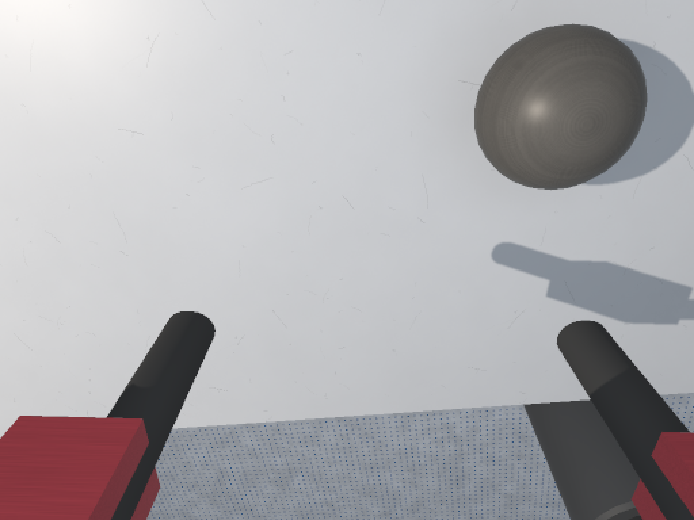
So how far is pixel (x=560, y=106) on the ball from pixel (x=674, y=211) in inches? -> About 5 in.
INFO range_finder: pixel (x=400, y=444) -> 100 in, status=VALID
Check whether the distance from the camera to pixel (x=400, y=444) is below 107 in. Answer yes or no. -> Yes.
